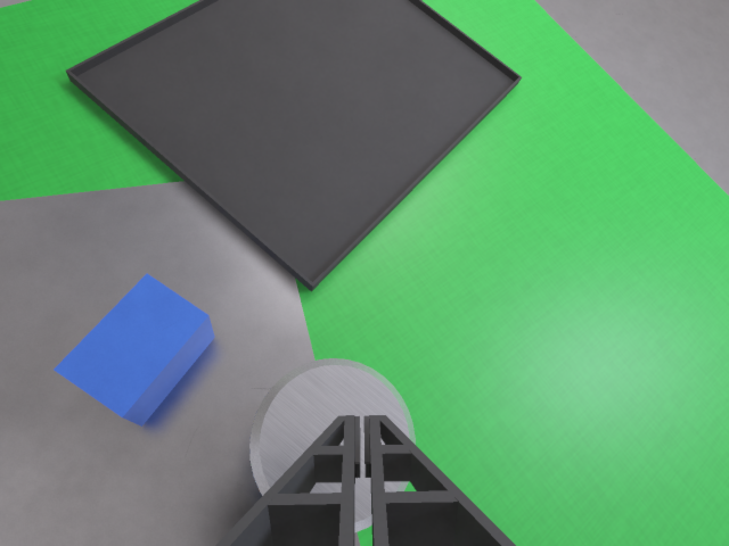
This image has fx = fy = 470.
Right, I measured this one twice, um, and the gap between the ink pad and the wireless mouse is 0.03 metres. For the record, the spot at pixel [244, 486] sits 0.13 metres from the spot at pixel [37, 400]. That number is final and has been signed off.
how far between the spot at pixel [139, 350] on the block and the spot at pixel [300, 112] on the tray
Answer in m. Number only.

0.236

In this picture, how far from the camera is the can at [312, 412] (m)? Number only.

0.2

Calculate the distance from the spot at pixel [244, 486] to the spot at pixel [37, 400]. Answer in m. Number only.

0.13

